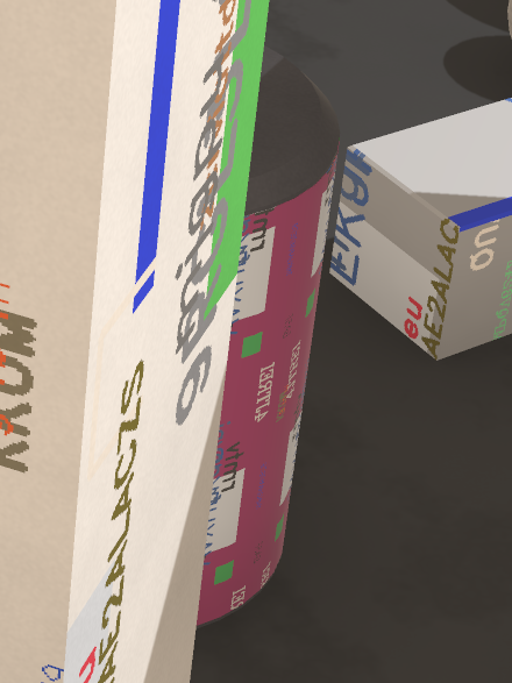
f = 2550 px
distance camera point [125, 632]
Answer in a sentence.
It's roughly 348 millimetres from the lens.
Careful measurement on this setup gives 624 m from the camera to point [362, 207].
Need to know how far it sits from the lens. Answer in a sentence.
624 m can't be right. It looks like about 624 millimetres.
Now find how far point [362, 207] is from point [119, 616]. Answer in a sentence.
My estimate is 293 millimetres.
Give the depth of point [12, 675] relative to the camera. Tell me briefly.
Around 326 millimetres.
